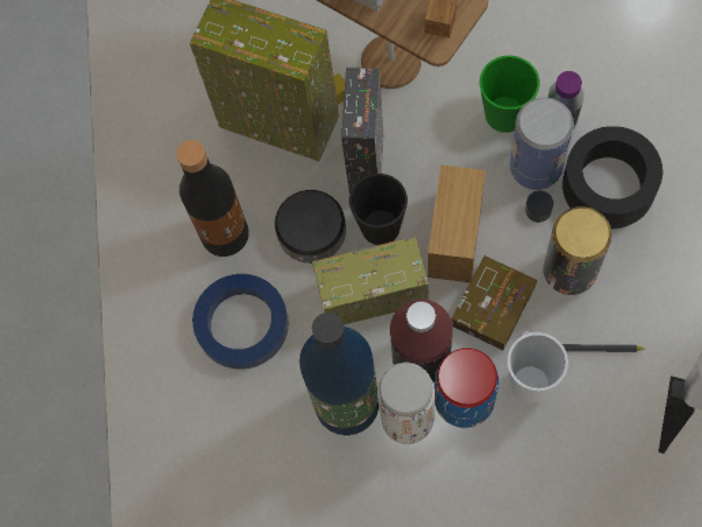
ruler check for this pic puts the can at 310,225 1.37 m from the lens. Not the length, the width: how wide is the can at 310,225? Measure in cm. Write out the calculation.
Distance from the camera = 137.0 cm (as stated)
Edge pixels: (277, 236), (344, 215)
Apparent size = √((344 − 277)² + (236 − 215)²) = 70 px
Focal length ≈ 1230 px
Actual size = distance from the camera × apparent size / focal length = 137.0 × 70 / 1230 = 7.8 cm
